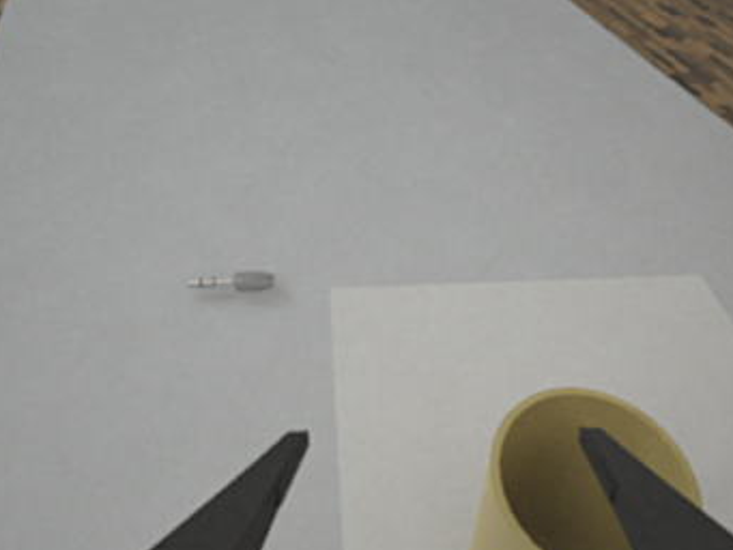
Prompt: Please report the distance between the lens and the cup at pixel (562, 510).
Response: ~21.7 cm

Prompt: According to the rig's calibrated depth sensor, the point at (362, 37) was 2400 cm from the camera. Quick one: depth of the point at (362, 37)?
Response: I think there's been a mix-up: it looks like 65.7 cm, not 2400 cm.

